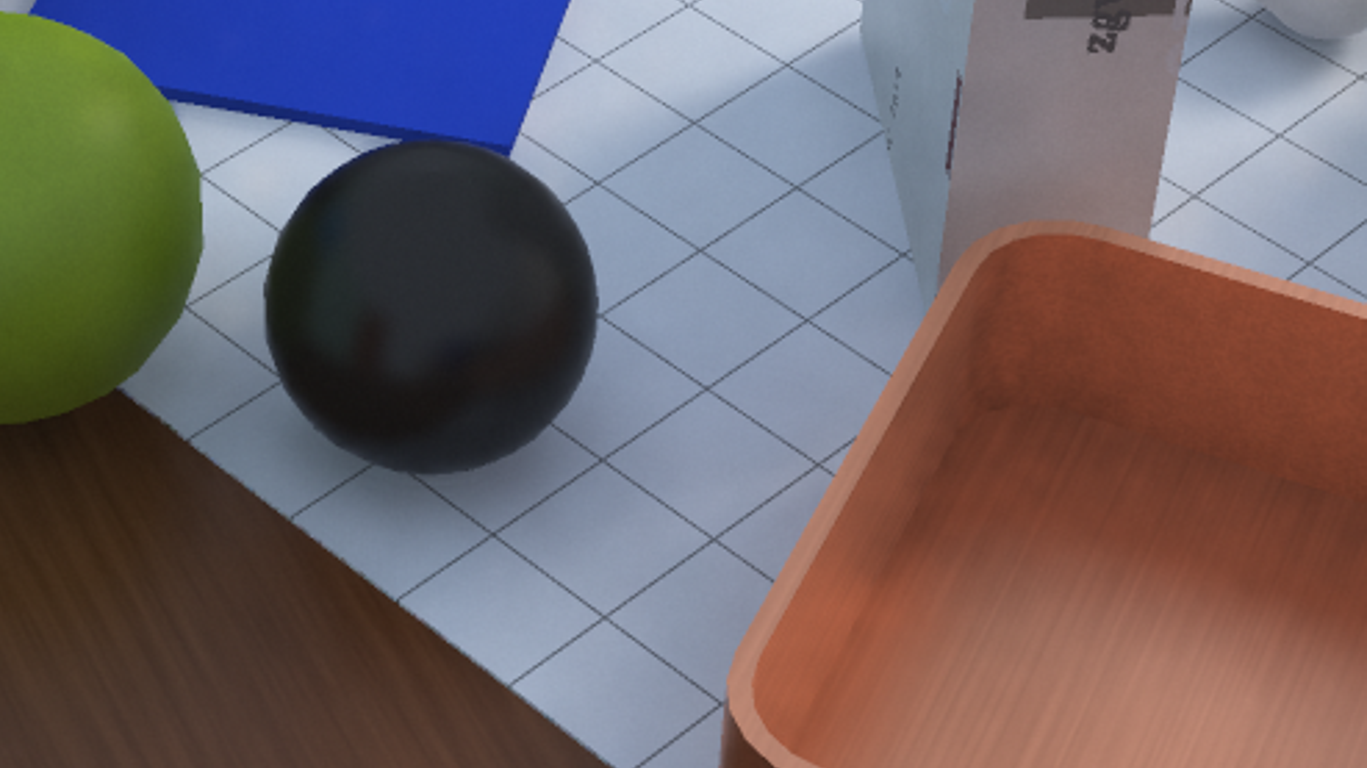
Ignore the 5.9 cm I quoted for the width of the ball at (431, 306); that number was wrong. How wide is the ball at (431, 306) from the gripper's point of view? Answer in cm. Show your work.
Depth ≈ 61.2 cm
Opposite edges: (264, 306), (597, 306)
Apparent size = 597 - 264 = 333 px
Focal length ≈ 3680 px
Physical size = depth * apparent size / focal length = 61.2 * 333 / 3680 = 5.5 cm
